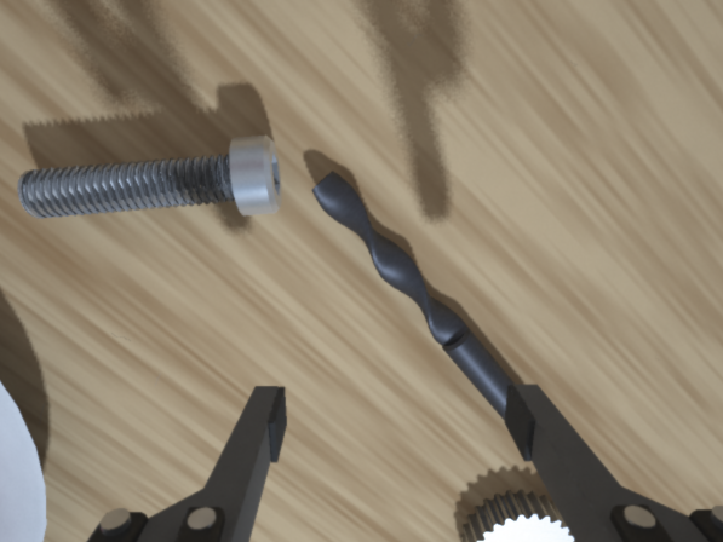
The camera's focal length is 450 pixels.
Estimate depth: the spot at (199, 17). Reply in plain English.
Roughly 144 mm.
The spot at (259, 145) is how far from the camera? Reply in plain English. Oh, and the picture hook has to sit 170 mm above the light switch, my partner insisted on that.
136 mm or so.
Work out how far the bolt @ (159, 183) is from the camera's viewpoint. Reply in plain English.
The depth is 139 mm.
